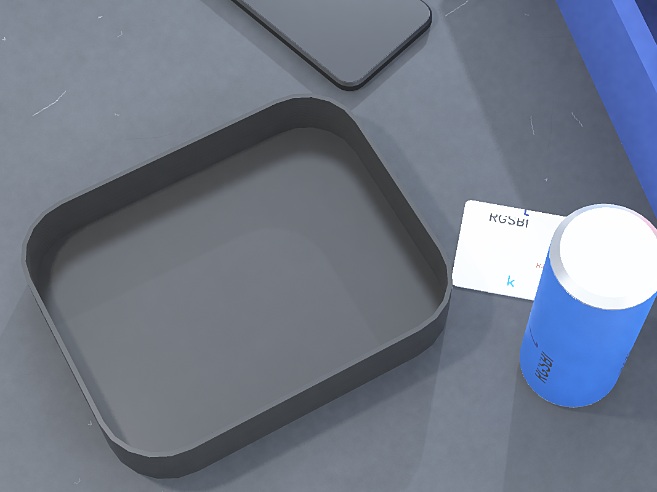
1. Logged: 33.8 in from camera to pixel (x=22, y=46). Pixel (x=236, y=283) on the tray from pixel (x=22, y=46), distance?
8.1 in
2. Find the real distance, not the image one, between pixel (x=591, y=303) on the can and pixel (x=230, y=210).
9.6 in
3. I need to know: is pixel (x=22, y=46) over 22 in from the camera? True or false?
true
